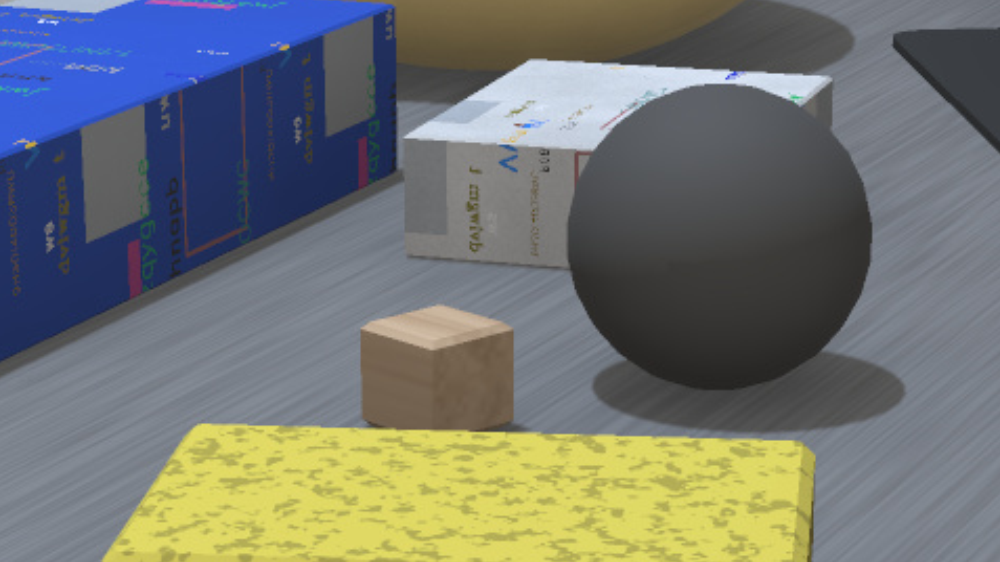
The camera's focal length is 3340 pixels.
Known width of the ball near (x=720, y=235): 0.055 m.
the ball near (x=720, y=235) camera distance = 0.597 m.
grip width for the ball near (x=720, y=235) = 0.055 m.
